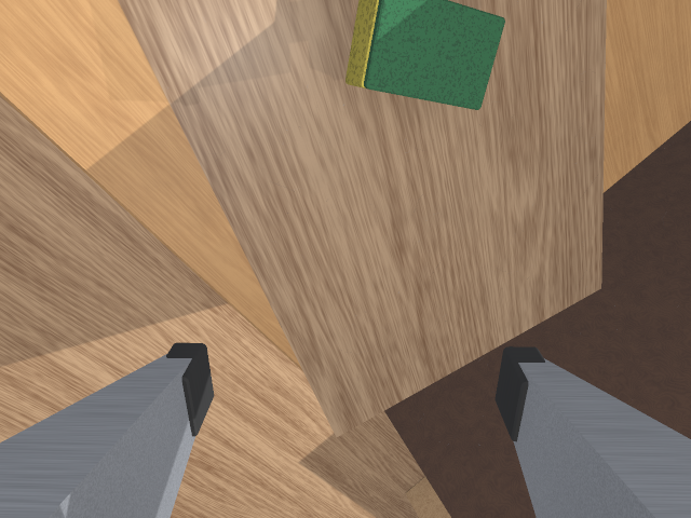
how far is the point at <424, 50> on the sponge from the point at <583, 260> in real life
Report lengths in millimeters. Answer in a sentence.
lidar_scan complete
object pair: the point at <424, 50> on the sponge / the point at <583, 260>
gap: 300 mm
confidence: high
It's 300 mm, as stated.
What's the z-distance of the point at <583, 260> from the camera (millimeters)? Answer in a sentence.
The depth is 453 mm.
